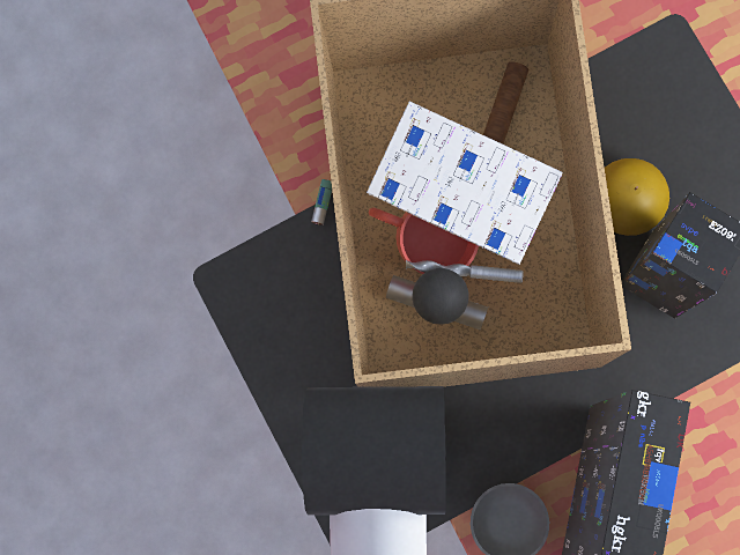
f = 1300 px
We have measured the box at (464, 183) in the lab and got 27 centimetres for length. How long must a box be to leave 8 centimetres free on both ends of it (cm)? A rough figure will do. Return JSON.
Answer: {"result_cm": 43}
